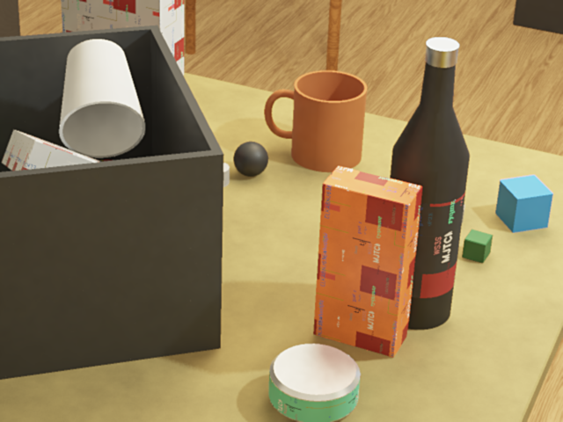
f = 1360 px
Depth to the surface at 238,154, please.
about 1.62 m
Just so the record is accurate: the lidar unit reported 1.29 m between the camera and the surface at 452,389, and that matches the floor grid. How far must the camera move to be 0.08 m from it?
1.21 m
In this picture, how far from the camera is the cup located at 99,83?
about 1.34 m
